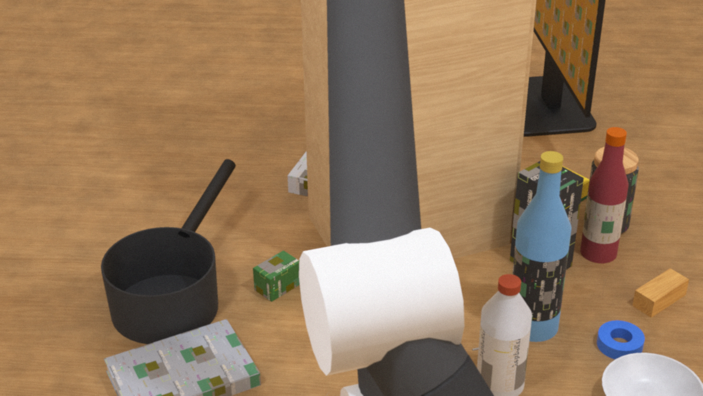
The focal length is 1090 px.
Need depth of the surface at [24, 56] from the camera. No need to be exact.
~2.4 m
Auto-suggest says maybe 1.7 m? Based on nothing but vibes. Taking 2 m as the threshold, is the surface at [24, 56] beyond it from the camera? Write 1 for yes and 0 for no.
1
